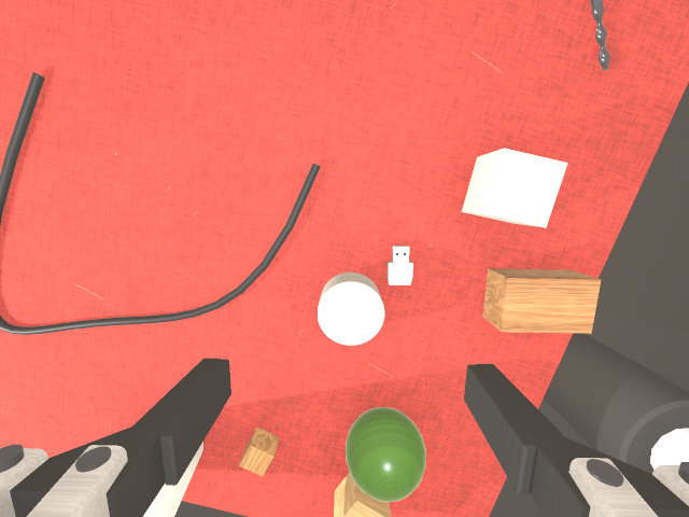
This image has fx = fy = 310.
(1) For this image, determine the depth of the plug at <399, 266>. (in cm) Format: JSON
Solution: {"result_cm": 22}
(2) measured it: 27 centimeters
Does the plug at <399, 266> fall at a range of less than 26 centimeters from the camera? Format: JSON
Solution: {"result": false}
